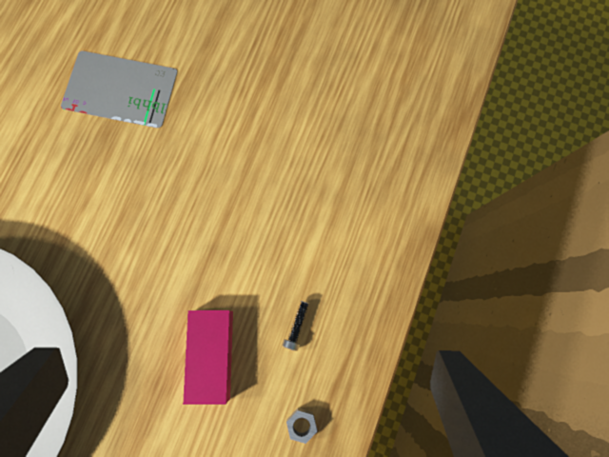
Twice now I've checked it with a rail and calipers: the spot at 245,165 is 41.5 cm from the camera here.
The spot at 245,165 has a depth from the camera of 41.5 cm.
